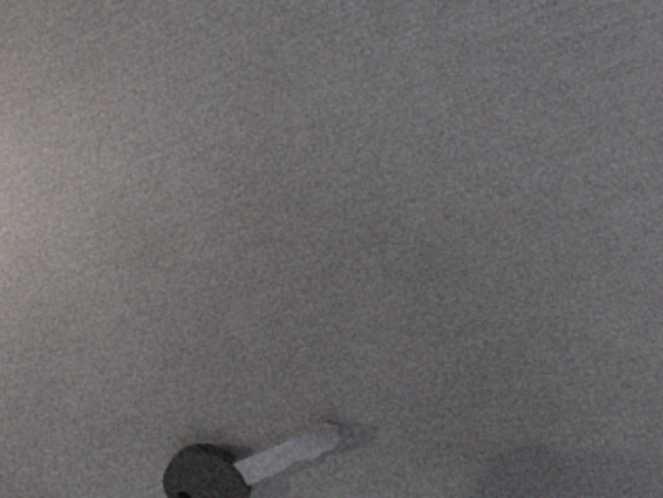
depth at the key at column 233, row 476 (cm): 12.2
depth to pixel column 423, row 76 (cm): 10
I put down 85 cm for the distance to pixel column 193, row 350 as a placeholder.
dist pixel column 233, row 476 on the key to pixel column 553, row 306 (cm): 7.8
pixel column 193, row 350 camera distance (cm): 11.9
